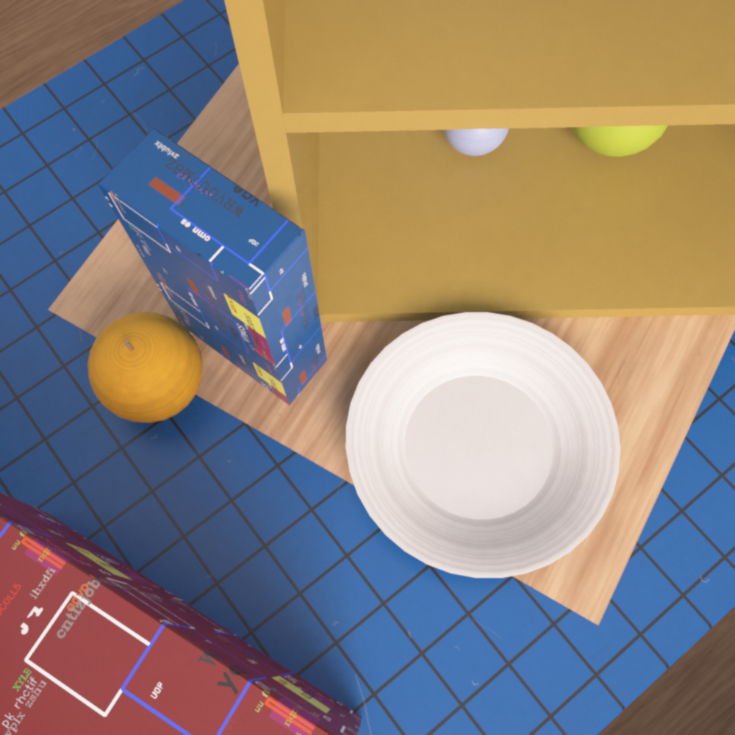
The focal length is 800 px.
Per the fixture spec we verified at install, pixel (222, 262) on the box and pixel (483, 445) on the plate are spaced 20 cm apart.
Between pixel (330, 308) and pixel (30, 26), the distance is 141.3 cm.
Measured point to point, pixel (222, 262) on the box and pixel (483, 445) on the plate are 20 cm apart.
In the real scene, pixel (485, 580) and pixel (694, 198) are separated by 27.1 cm, point to point.
